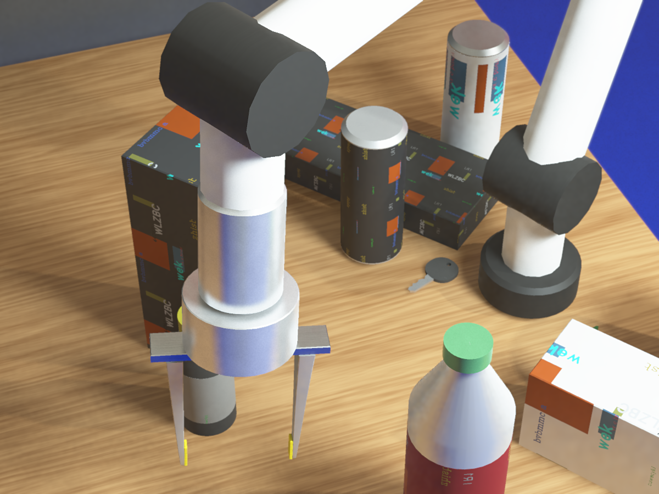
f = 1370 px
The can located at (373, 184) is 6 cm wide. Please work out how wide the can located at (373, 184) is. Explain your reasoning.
Real size = 6.0 cm (from the question)
There's nothing to calculate: the width is 6.0 cm.
